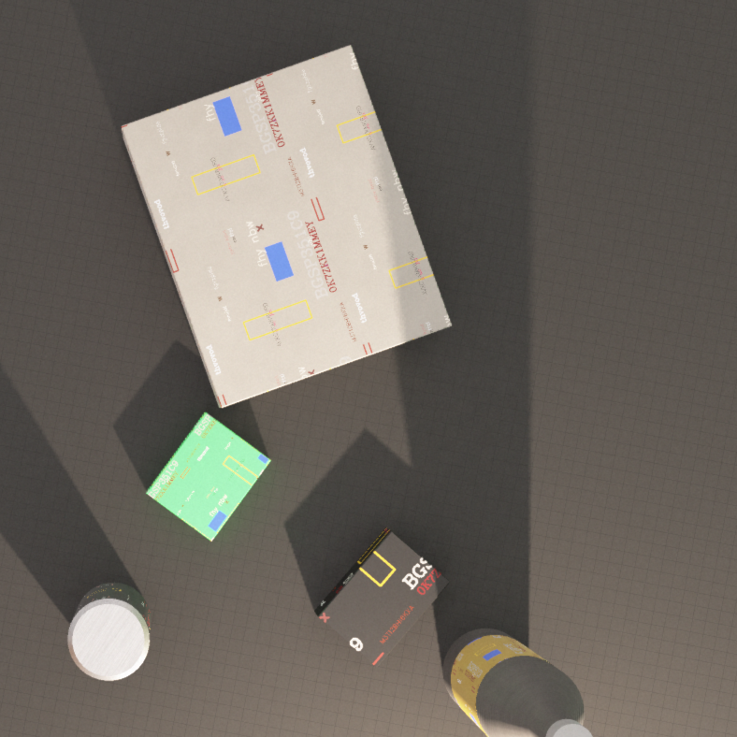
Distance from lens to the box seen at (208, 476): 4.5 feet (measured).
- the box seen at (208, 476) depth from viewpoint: 4.5 feet
